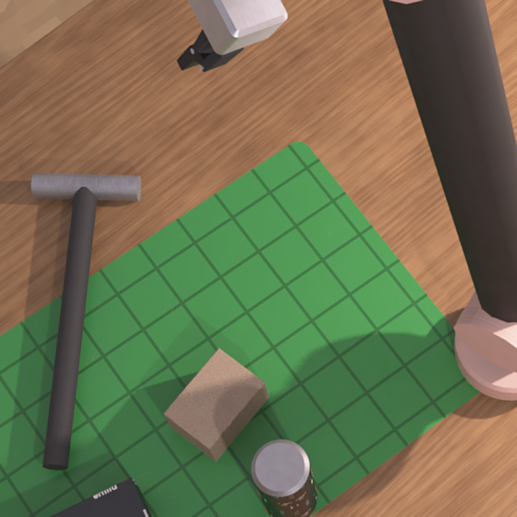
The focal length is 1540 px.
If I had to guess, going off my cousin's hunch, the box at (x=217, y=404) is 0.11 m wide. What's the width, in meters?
0.09
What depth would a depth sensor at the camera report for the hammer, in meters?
1.57
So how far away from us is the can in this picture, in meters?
1.39
